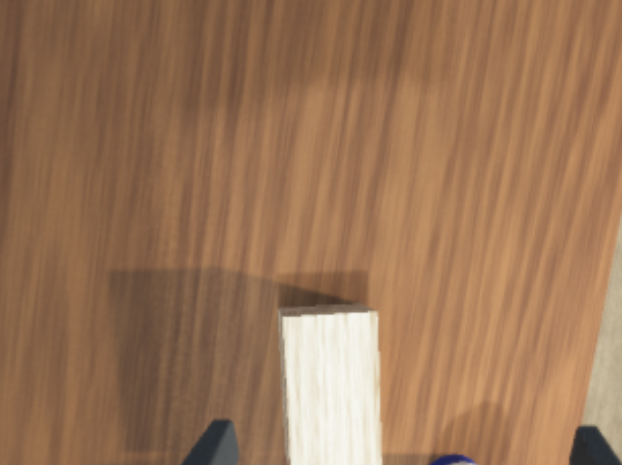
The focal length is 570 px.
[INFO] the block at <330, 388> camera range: 31.3 cm
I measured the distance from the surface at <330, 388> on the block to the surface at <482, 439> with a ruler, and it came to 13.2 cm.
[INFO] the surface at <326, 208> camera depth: 35.7 cm
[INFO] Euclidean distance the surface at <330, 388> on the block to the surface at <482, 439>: 13.2 cm
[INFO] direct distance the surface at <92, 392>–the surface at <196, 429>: 6.1 cm
